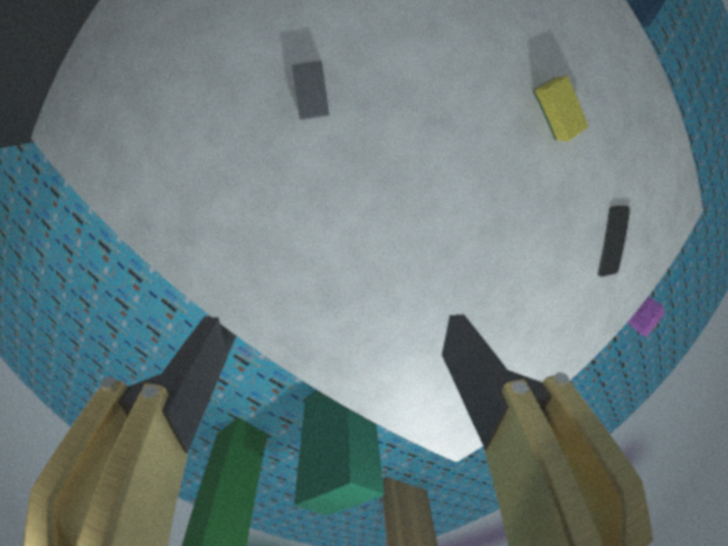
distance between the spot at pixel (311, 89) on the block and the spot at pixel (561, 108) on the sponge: 14 in
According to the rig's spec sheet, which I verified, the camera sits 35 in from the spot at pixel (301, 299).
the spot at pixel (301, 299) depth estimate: 35 in
